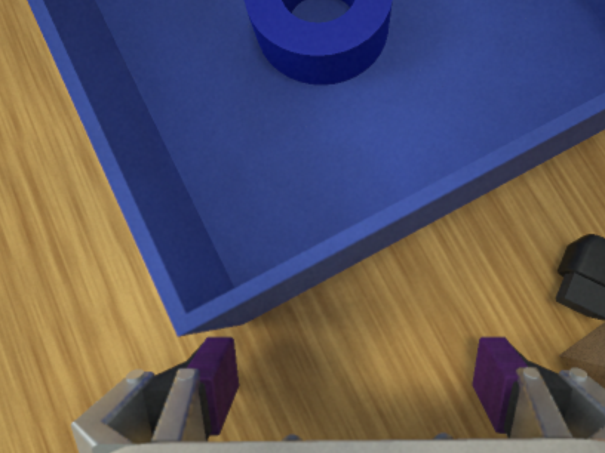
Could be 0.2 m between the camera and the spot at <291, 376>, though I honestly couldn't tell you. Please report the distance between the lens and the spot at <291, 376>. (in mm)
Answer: 138mm.
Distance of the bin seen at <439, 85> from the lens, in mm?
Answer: 154mm.
